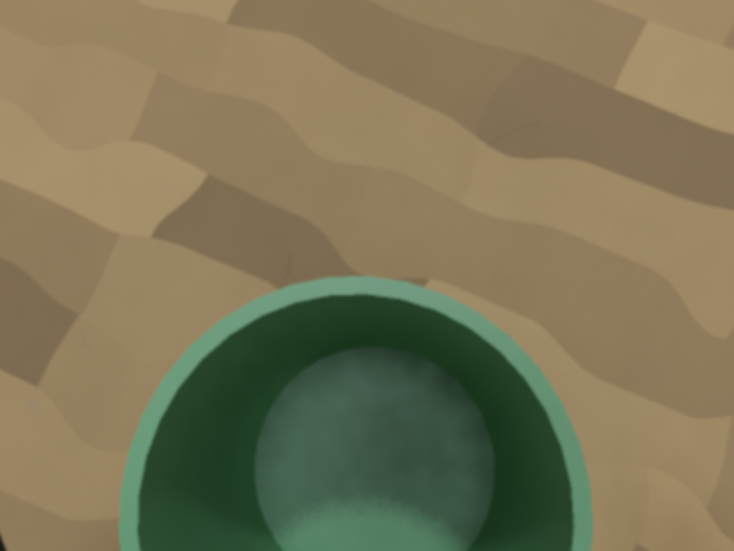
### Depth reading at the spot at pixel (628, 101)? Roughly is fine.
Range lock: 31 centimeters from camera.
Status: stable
31 centimeters

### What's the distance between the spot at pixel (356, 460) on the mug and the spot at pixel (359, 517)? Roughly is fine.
approximately 2 centimeters

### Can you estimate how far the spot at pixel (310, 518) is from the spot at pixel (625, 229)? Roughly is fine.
approximately 15 centimeters

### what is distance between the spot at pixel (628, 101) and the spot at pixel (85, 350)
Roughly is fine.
approximately 23 centimeters

